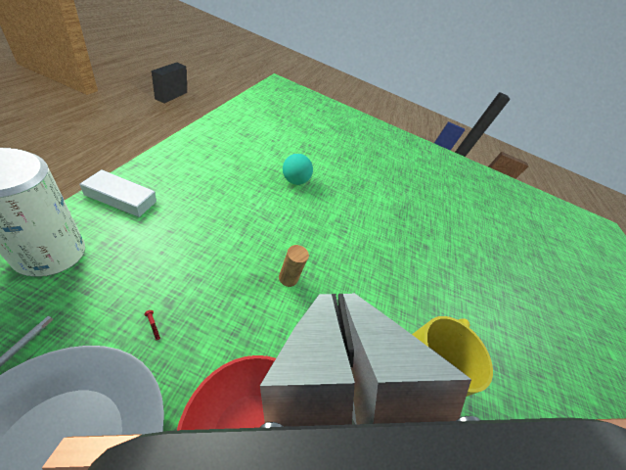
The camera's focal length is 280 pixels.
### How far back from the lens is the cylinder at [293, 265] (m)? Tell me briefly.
Roughly 0.35m from the viewpoint.

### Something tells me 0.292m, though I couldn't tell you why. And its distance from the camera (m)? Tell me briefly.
Roughly 0.35m.

